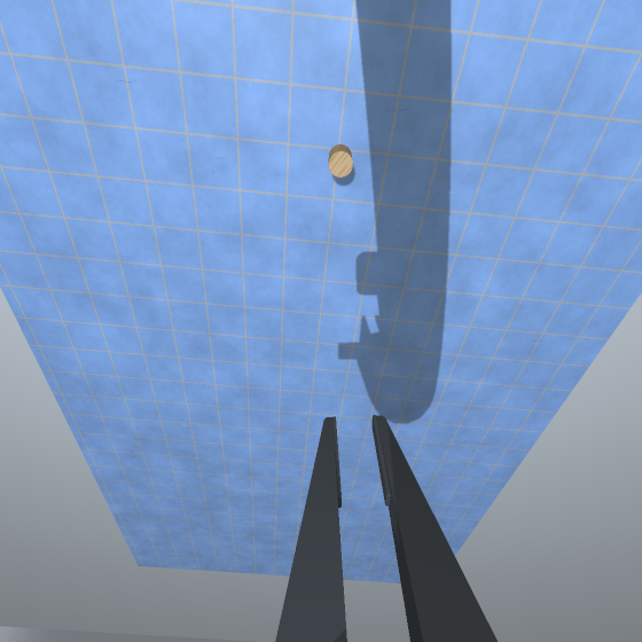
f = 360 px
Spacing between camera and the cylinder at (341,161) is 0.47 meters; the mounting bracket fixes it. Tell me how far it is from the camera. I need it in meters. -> 0.47 m
